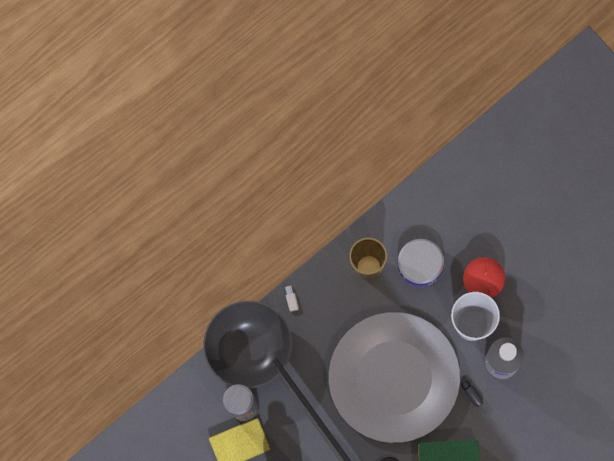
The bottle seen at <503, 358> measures 0.06 meters across.
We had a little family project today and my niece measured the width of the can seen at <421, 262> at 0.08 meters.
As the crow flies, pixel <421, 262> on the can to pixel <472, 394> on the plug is 0.25 meters.
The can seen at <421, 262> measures 0.08 meters across.
